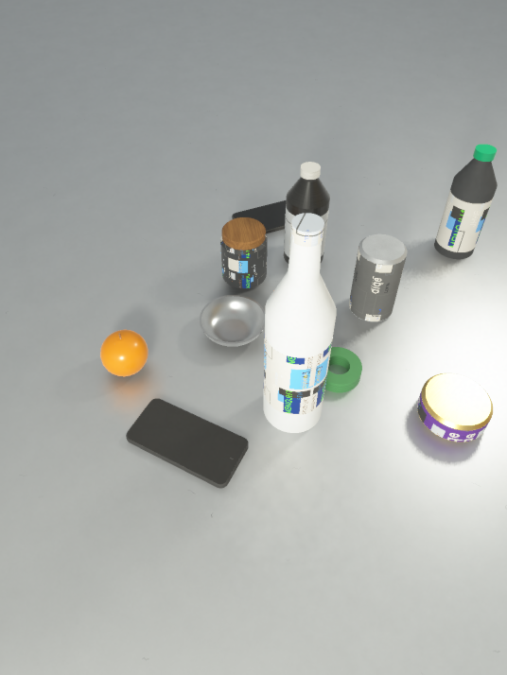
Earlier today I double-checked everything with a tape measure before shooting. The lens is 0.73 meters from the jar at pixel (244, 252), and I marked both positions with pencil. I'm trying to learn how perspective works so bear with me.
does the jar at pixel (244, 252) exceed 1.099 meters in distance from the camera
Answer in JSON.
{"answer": false}
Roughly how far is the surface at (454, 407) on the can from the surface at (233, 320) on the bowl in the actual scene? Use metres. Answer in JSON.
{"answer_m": 0.299}
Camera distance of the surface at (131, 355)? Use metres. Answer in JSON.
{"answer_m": 0.646}
